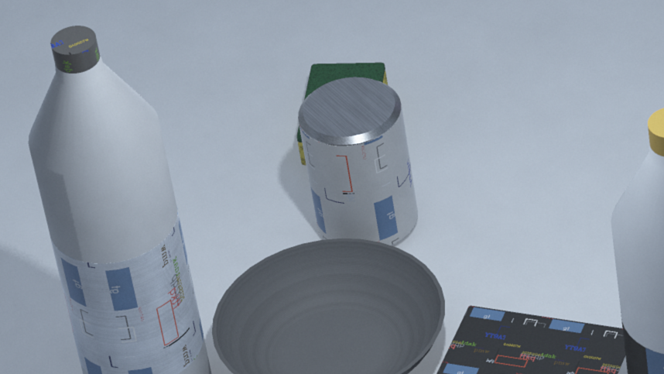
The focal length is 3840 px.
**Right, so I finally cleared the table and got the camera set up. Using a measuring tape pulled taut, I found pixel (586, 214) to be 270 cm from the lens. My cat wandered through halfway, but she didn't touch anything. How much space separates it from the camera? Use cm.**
270 cm

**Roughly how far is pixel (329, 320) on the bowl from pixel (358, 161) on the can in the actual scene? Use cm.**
11 cm

